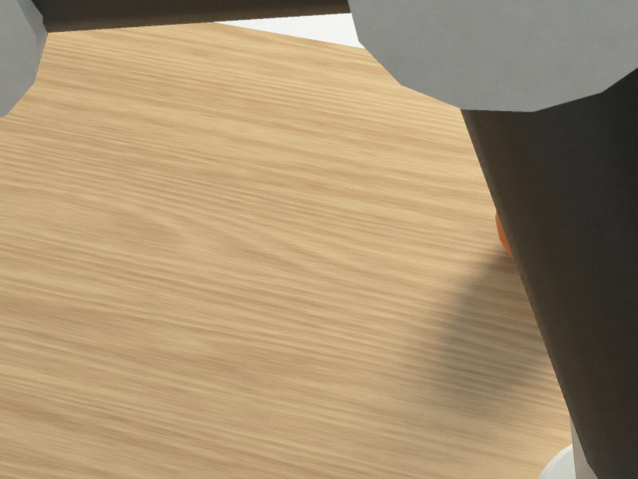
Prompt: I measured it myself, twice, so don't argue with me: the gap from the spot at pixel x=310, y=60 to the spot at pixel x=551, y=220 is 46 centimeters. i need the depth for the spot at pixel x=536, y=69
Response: 25.6 centimeters

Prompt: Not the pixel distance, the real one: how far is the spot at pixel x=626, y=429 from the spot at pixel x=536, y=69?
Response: 19.2 centimeters

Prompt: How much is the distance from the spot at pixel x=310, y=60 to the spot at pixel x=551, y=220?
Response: 46 centimeters

